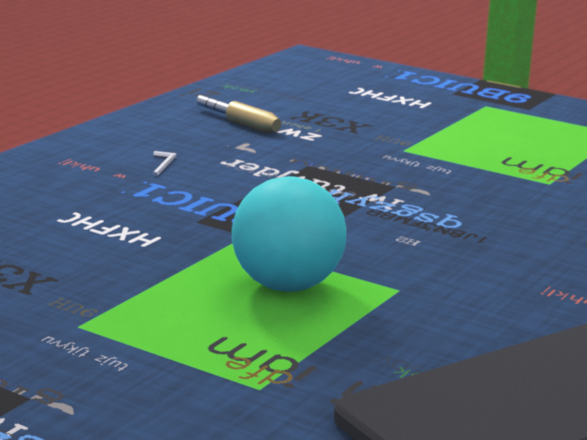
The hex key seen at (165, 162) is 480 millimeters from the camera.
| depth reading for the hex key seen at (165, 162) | 480 millimeters. |
